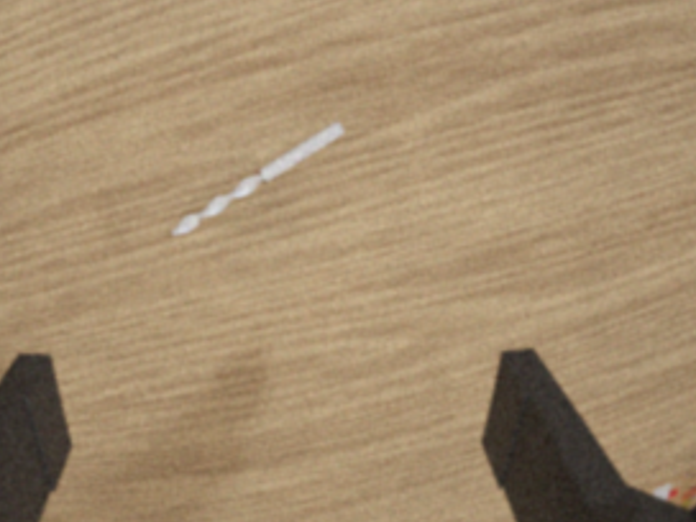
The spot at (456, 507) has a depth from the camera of 28 centimetres.
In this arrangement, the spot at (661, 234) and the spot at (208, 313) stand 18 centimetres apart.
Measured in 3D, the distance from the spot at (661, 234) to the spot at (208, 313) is 18 centimetres.
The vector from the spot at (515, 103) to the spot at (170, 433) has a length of 19 centimetres.
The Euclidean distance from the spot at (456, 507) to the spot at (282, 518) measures 8 centimetres.
